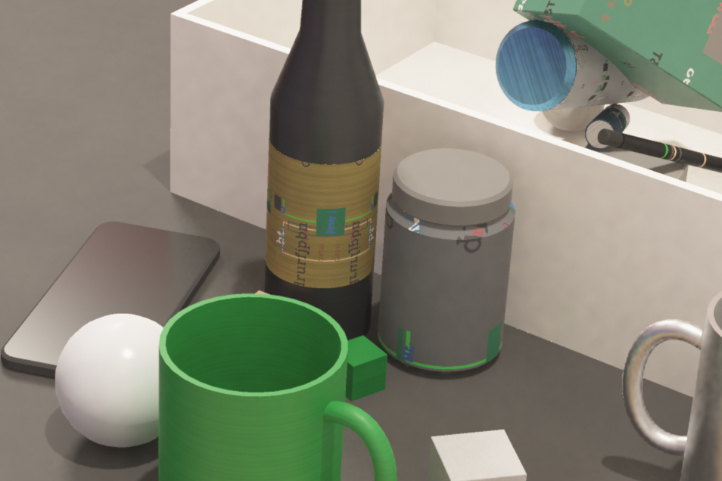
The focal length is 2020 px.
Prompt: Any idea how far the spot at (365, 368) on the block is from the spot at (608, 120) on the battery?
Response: Somewhere around 24.1 cm.

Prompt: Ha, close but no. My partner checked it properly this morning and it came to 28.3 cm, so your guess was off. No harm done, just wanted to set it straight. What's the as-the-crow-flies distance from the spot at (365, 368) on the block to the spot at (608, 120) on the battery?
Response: I get 28.3 cm.

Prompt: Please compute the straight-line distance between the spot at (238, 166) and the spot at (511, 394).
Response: 28.1 cm

